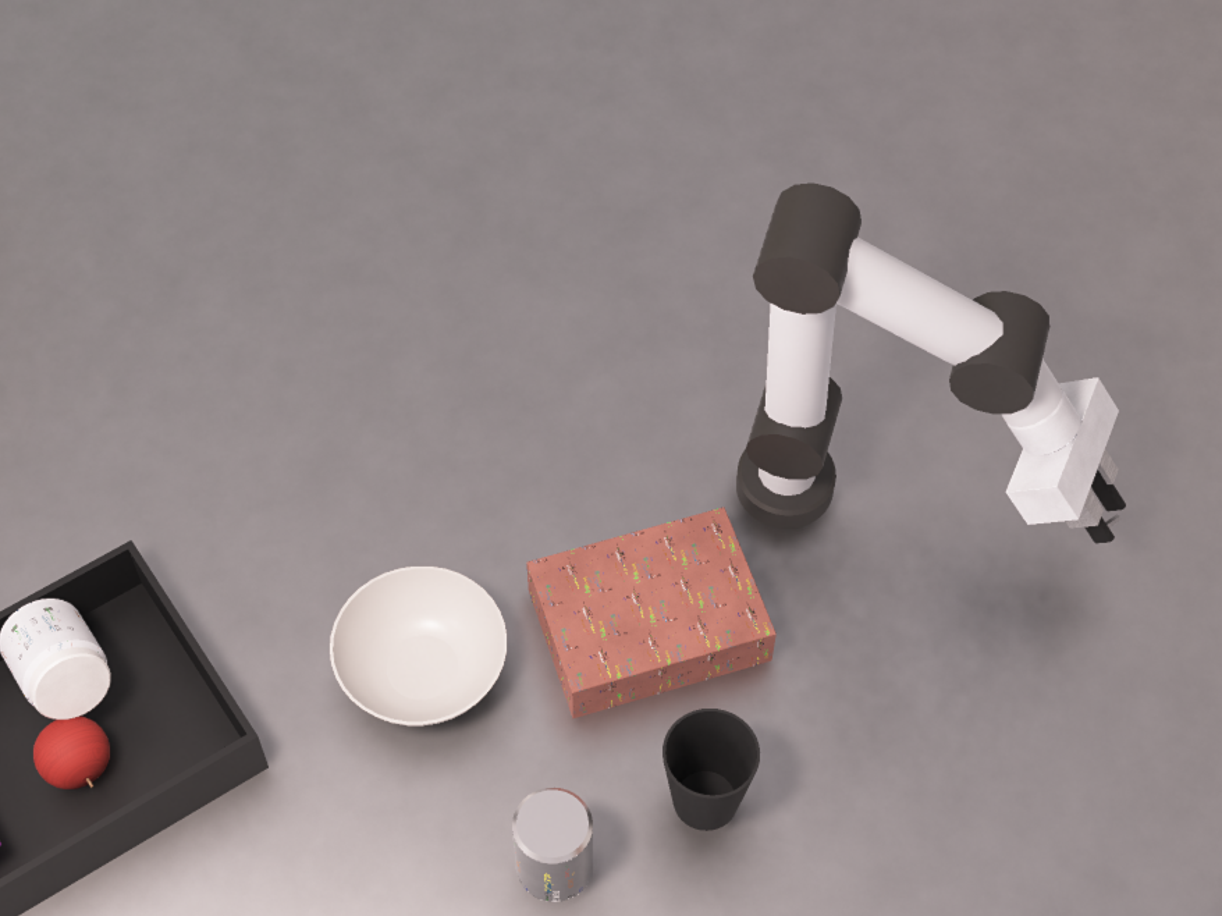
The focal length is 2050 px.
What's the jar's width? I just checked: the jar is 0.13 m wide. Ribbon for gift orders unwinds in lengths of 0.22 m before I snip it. 0.13 m
